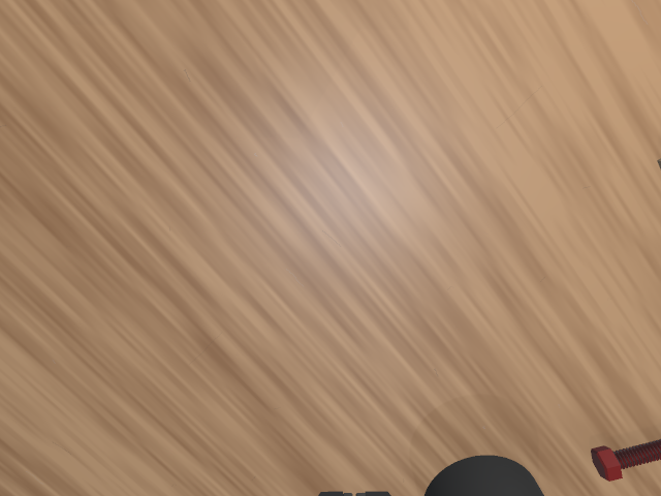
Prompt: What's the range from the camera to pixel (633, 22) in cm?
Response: 17.5 cm.

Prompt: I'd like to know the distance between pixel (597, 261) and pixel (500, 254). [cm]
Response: 3.9 cm.

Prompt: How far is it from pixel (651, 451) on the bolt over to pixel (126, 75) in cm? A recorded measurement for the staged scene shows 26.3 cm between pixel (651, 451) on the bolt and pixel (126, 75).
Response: 26.3 cm.

